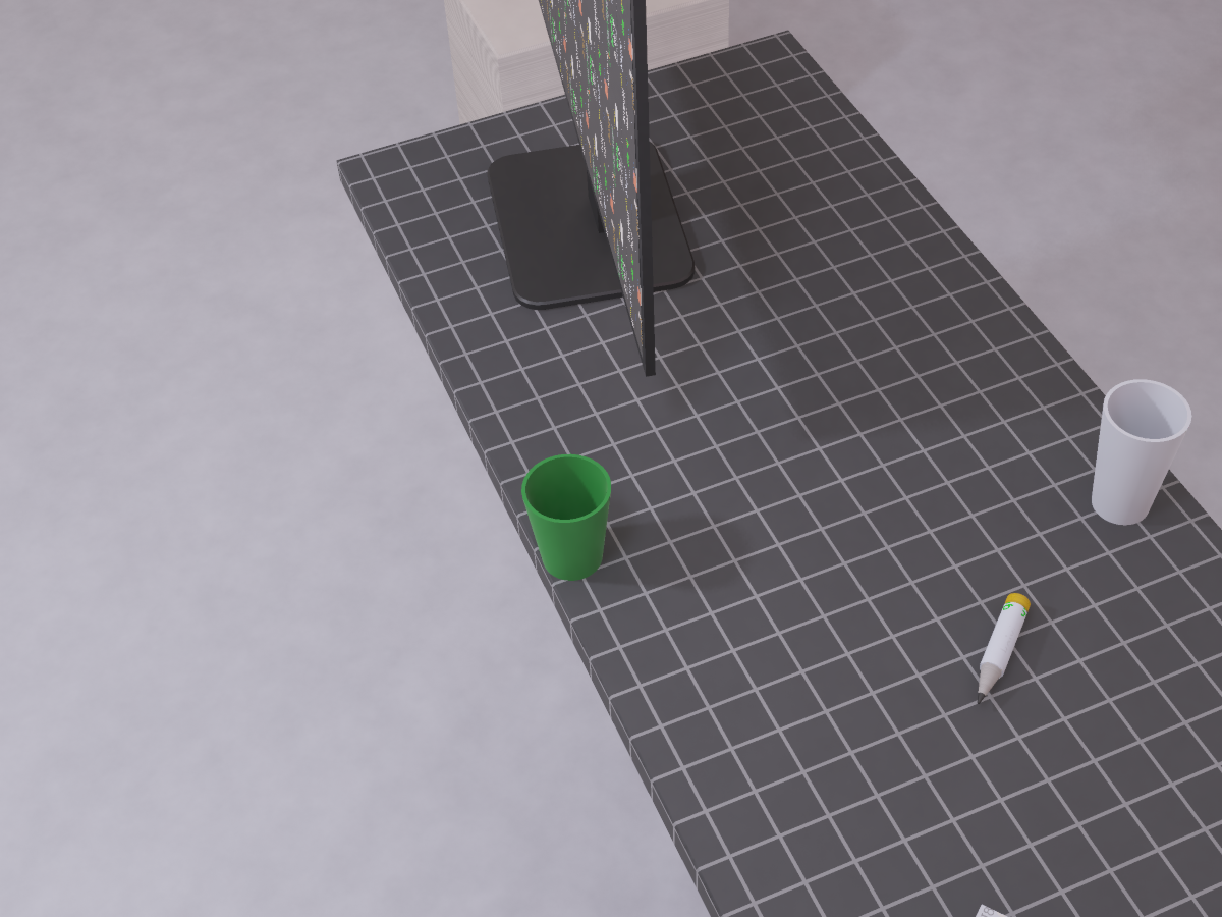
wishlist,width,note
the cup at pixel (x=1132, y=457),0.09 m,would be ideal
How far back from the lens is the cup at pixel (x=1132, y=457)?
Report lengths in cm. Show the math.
True size ≈ 5.8 cm
Edge pixels: (1099, 435), (1168, 468)
Size in the image = √((1168 − 1099)² + (468 − 435)²) = 76 px
Focal length ≈ 1700 px
Distance = focal length × true size ÷ size in the image = 1700 × 5.8 ÷ 76 = 129.7 cm
